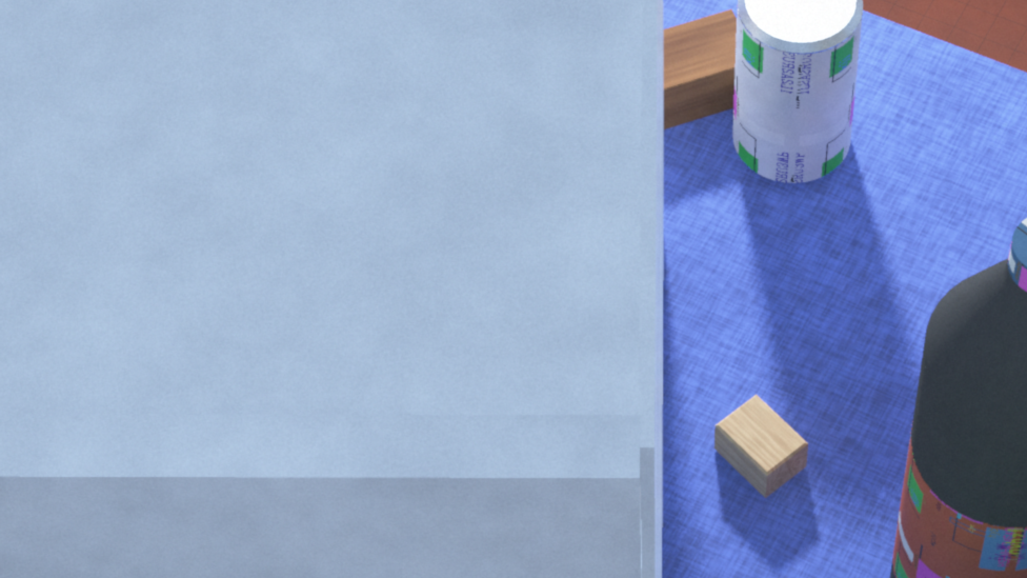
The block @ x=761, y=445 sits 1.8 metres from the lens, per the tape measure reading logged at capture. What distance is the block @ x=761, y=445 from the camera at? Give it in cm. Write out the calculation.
Distance ≈ 180.0 cm (as stated)
So the depth is 180.0 cm.
